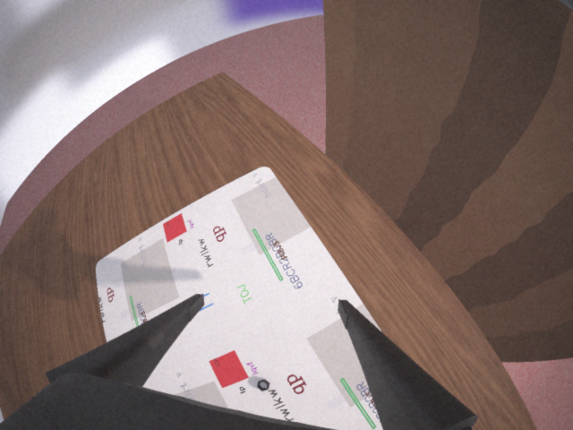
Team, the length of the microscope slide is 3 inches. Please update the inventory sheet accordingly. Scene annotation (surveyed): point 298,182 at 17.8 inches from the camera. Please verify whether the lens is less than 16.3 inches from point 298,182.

no

